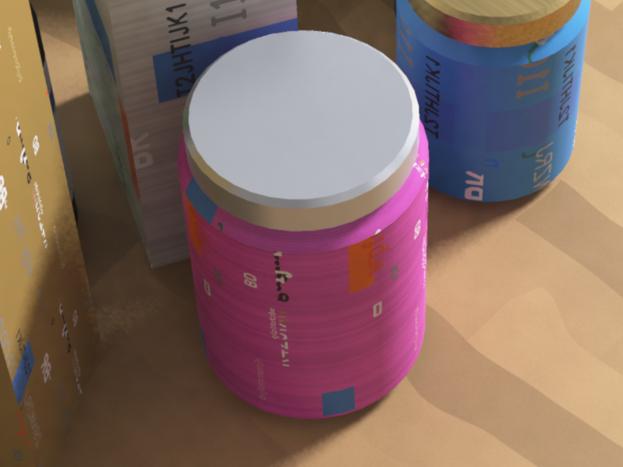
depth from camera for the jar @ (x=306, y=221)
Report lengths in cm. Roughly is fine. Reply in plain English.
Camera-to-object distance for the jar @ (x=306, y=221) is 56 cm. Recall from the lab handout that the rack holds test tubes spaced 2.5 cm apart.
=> No need to estimate: it's 56 cm.
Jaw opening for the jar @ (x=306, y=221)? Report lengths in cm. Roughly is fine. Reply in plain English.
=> 8 cm wide.
